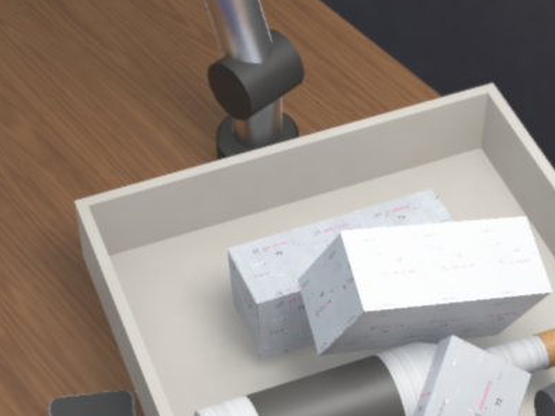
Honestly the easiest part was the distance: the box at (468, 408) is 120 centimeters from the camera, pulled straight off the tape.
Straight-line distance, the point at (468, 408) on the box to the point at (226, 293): 27.9 centimeters.
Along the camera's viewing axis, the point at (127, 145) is 151.7 centimeters out.
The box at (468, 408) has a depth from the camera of 120 centimeters.
